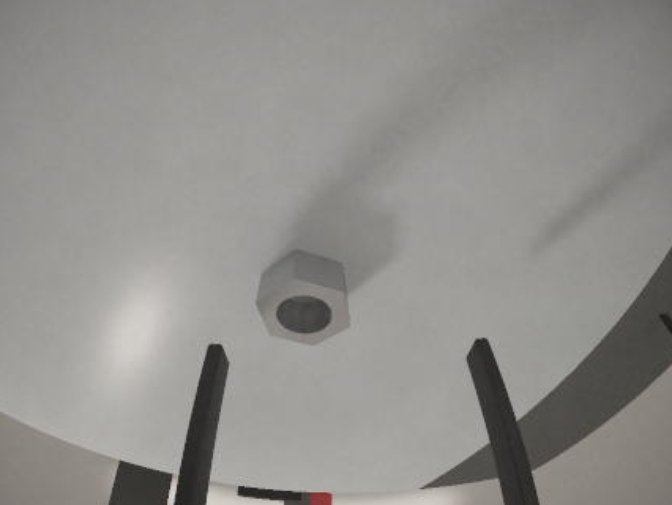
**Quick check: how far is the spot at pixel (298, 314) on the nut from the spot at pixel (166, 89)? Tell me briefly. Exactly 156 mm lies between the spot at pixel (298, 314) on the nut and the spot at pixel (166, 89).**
It's 156 mm, as stated.

